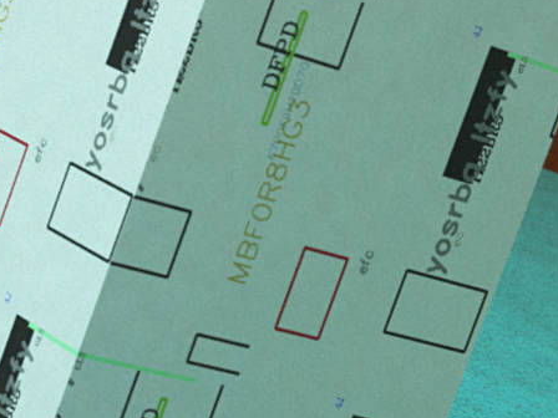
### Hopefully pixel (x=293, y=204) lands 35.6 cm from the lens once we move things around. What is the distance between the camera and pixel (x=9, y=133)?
43.8 cm

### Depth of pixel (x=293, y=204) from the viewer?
42.8 cm

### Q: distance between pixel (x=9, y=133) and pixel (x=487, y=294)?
7.5 cm

